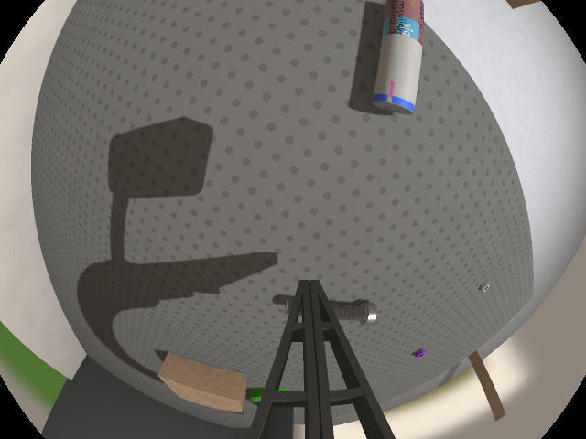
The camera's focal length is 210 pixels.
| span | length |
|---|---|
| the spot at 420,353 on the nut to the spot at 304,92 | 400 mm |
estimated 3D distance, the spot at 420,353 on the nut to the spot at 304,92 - 400 mm.
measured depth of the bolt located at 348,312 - 185 mm.
